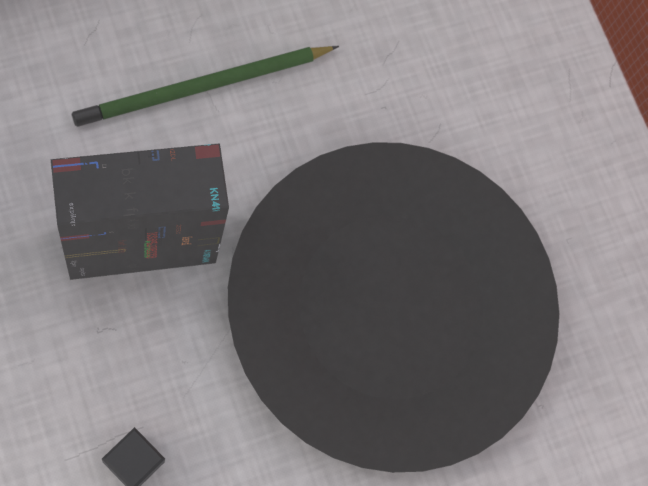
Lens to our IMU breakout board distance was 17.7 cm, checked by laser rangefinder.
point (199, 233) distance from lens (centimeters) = 51.9
